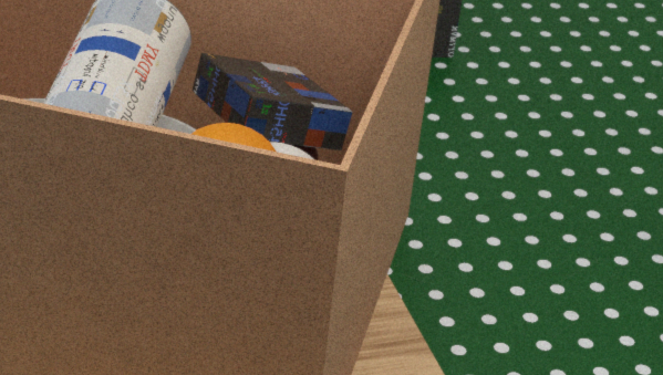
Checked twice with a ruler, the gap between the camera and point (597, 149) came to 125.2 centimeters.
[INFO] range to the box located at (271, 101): 94.9 centimeters
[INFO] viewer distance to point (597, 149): 125.2 centimeters
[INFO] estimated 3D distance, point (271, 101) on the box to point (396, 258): 19.9 centimeters
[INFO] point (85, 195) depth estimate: 79.4 centimeters
